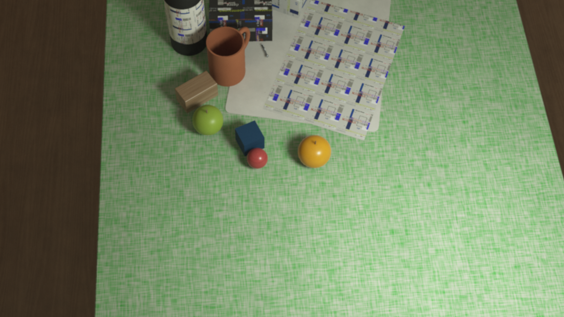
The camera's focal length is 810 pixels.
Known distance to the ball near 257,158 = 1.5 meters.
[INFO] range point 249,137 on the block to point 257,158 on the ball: 0.05 meters
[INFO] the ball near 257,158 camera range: 1.5 meters
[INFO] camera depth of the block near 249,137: 1.52 meters
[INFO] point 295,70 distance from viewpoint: 1.64 meters
